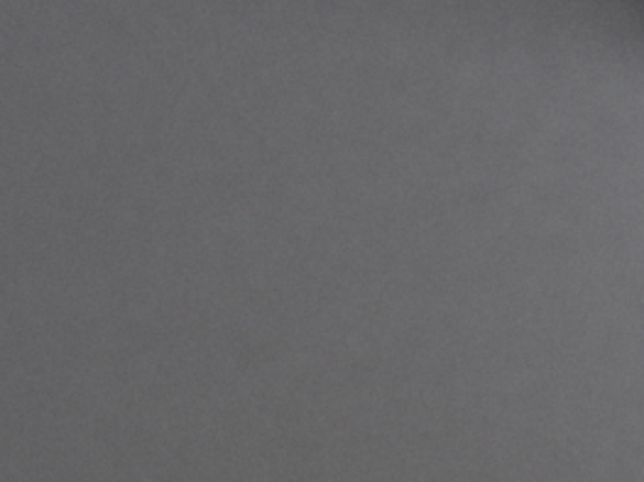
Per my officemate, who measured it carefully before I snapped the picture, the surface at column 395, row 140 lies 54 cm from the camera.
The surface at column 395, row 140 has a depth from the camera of 54 cm.
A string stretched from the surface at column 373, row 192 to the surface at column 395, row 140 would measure 2 cm.
